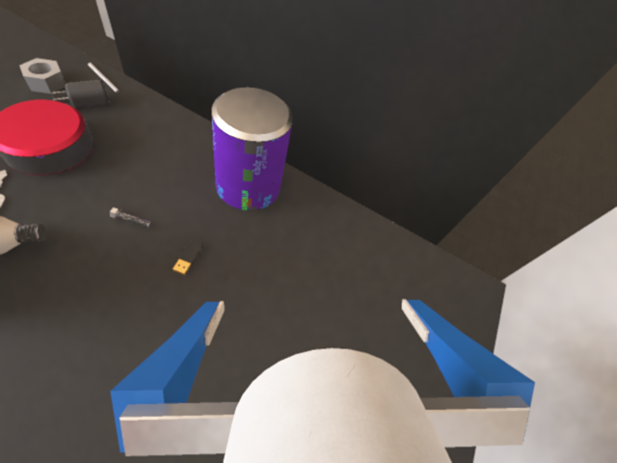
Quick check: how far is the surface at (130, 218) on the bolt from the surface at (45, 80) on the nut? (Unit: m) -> 0.228 meters
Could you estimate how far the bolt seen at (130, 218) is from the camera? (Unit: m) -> 0.339 meters
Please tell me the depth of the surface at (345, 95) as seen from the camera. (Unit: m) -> 0.729 meters
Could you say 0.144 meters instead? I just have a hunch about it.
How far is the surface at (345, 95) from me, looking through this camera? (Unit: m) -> 0.729 meters
